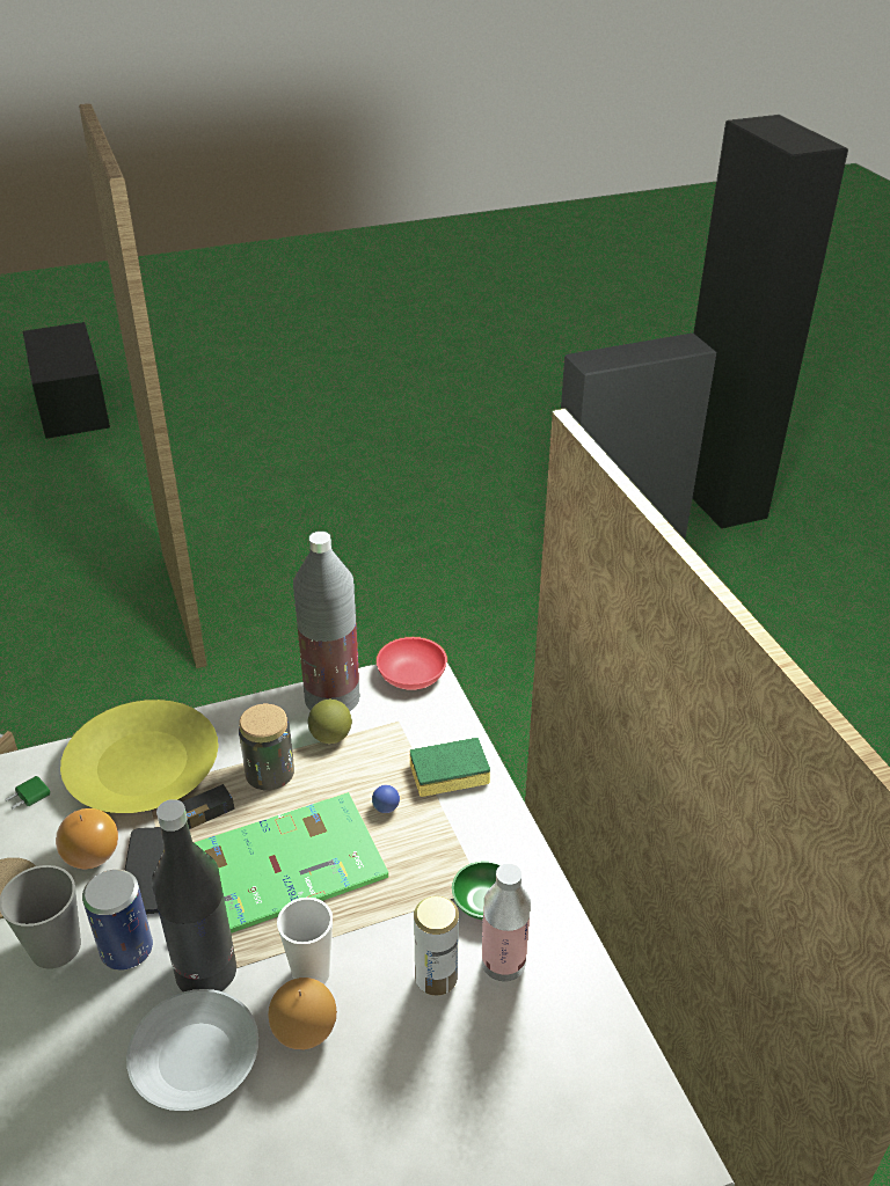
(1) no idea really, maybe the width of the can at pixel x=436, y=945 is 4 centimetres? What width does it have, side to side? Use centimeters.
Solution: about 5 centimetres
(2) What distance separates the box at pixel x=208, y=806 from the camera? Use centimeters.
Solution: about 159 centimetres
